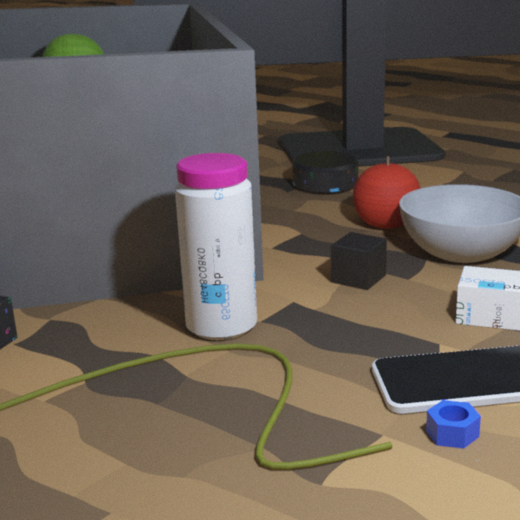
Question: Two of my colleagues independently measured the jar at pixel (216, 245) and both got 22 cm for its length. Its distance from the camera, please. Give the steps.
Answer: Real span = 22.0 cm (your figure)
Endpoints: (210, 153), (224, 339)
Span in pixels = sqrt((224 - 210)^2 + (339 - 153)^2) = 187 px
Focal length ≈ 880 px
Depth = focal length * real span / span in pixels = 880 * 22.0 / 187 = 103.5 cm
